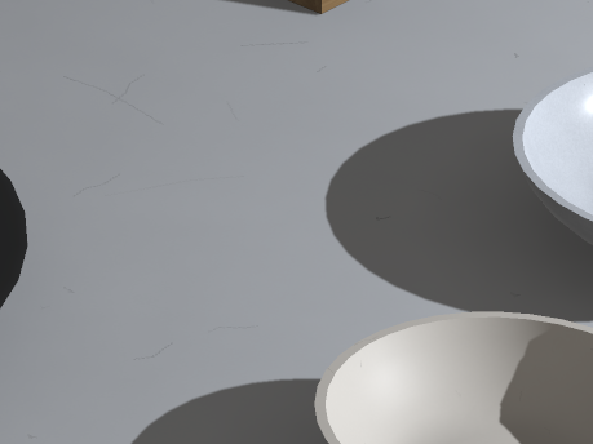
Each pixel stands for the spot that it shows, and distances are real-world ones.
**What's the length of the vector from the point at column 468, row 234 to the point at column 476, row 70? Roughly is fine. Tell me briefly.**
approx 11 centimeters

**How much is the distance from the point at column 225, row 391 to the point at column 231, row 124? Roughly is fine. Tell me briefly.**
16 centimeters or so.

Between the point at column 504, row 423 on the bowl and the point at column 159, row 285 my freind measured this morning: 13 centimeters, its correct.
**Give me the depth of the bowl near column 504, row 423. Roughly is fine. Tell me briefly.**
120 centimeters.

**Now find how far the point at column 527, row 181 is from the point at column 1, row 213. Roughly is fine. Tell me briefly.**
Straight line: 16 centimeters.

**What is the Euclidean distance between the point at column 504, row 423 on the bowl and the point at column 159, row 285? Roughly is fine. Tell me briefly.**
That's given as 13 centimeters.

